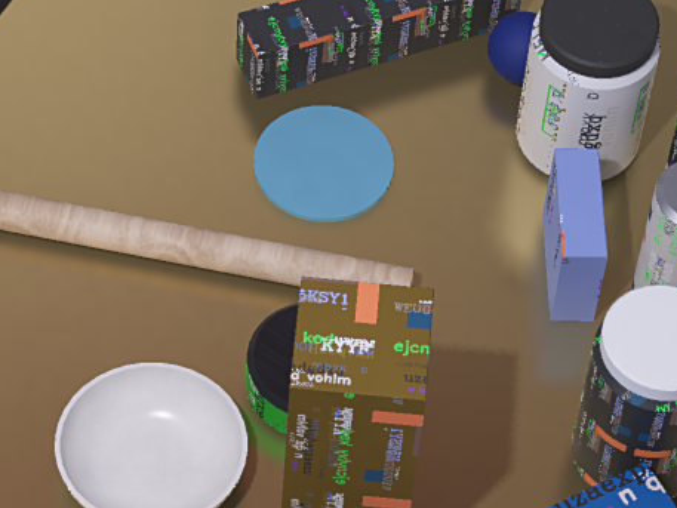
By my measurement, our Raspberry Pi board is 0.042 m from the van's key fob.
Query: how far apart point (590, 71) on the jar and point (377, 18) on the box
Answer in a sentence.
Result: Point (590, 71) on the jar and point (377, 18) on the box are 0.17 m apart.
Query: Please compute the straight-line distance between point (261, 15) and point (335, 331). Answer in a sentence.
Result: Point (261, 15) and point (335, 331) are 0.39 m apart.
